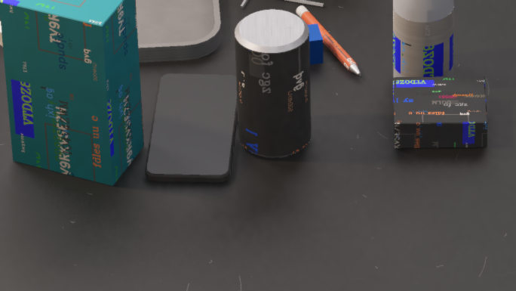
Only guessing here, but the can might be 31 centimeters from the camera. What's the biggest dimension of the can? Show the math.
Distance ≈ 303.9 cm
Edges: (270, 9), (276, 157)
Span in pixels = sqrt((276 - 270)^2 + (157 - 9)^2) = 148 px
Focal length ≈ 3400 px
True span = distance * span in pixels / focal length = 303.9 * 148 / 3400 = 13.2 cm
